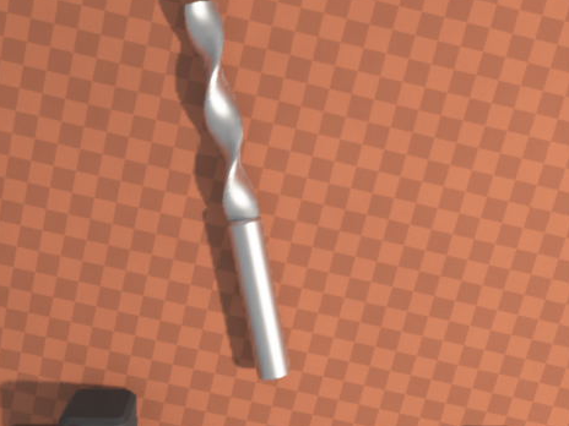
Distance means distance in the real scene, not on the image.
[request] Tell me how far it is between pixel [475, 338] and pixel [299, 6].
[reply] 140 millimetres.
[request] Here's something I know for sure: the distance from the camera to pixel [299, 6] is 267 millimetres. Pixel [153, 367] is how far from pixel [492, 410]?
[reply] 132 millimetres.
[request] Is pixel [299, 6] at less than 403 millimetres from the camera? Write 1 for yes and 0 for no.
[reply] 1
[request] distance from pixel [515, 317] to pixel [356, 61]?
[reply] 114 millimetres.
